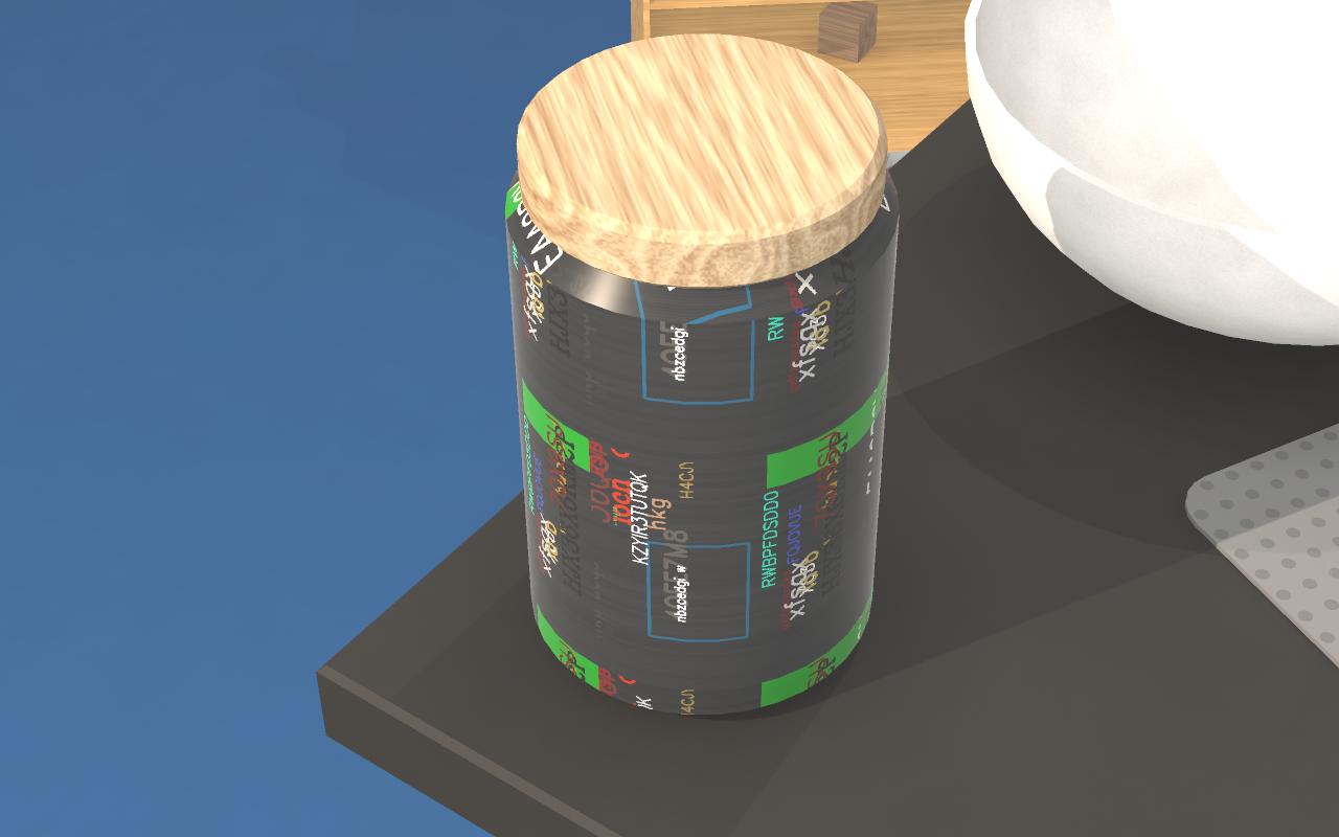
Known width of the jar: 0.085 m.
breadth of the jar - 0.085 m
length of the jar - 0.163 m
